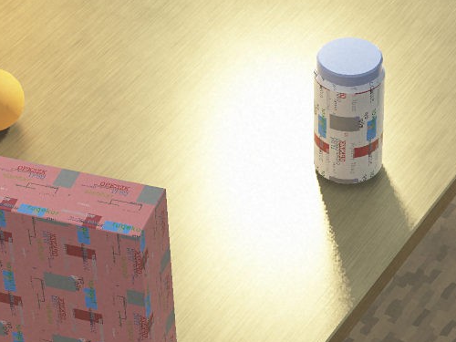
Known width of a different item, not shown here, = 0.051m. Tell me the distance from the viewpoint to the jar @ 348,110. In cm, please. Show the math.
Actual span: about 7.1 cm
Edge pixels: (314, 110), (383, 110)
Apparent span = 383 - 314 = 69 px
Focal length: about 1740 px
Depth = focal length * actual span / apparent span = 1740 * 7.1 / 69 = 179.0 cm
